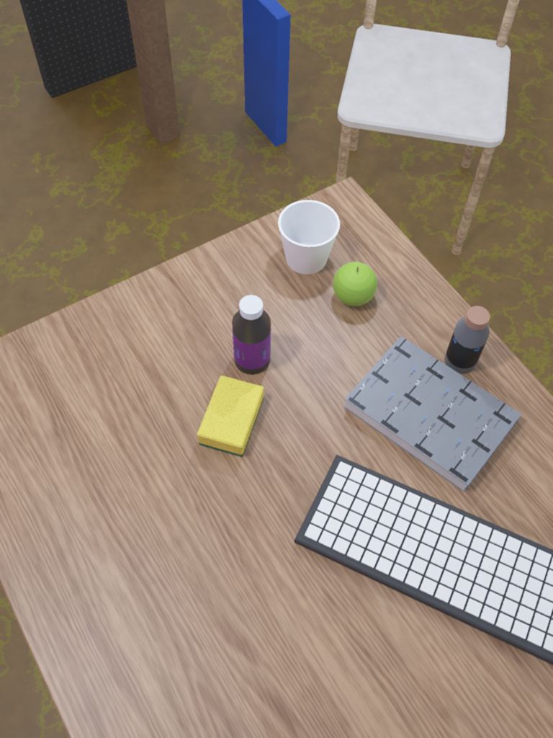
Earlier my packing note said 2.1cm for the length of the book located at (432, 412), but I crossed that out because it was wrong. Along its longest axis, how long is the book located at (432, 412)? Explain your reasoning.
Depth ≈ 106.5 cm
Endpoints: (372, 368), (492, 453)
Span in the image = sqrt((492 - 372)^2 + (453 - 368)^2) = 147 px
Focal length ≈ 790 px
Real span = depth * span in the image / focal length = 106.5 * 147 / 790 = 19.8 cm
